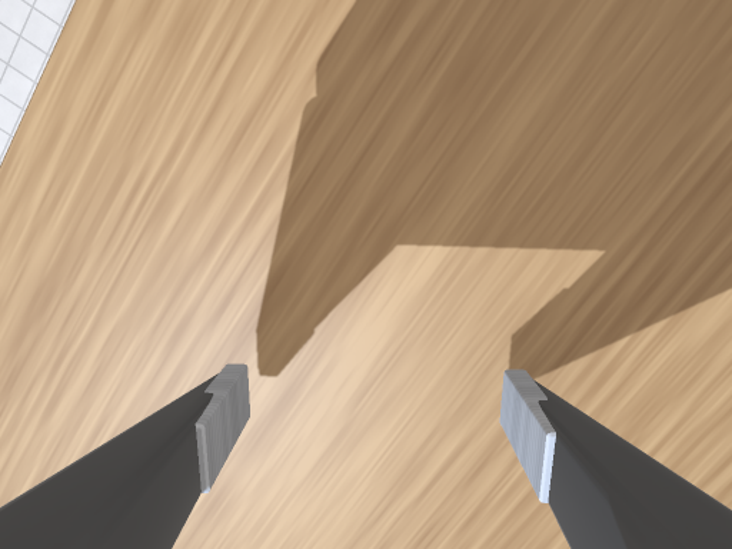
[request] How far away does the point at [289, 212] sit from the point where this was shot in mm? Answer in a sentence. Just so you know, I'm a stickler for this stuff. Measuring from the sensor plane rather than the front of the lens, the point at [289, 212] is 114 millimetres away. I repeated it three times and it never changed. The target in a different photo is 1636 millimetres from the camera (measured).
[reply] No need to estimate: it's 114 millimetres.
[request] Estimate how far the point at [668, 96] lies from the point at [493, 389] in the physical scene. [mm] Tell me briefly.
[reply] Straight line: 88 millimetres.
